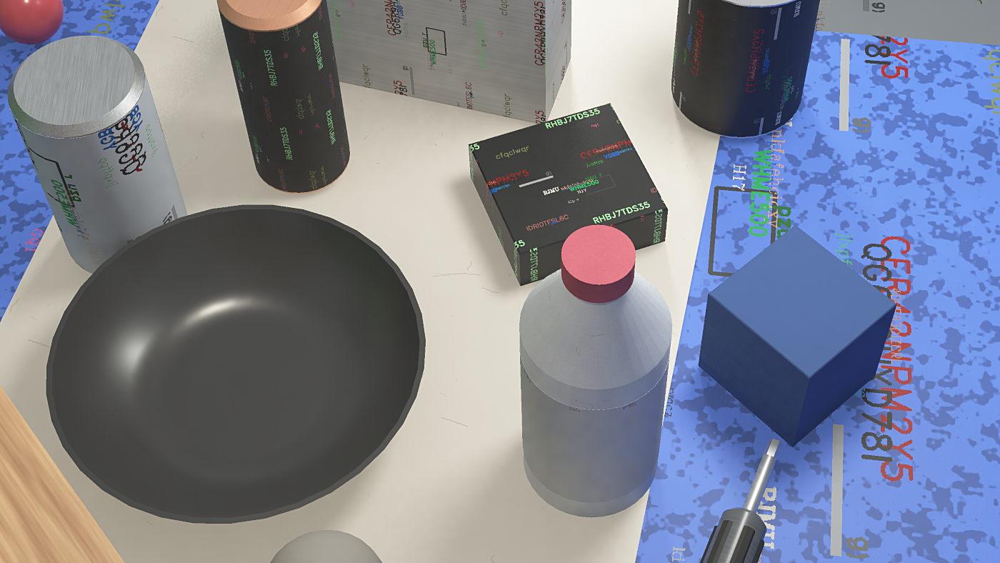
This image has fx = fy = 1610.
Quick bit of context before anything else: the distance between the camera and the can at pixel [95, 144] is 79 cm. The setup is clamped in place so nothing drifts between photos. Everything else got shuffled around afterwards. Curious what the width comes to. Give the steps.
Depth ~ 79.0 cm, as given
Opposite edges: (36, 172), (159, 122)
Apparent size = sqrt((159 - 36)**2 + (172 - 122)**2) = 133 px
True size = depth * apparent size / focal length = 79.0 * 133 / 1610 = 6.5 cm
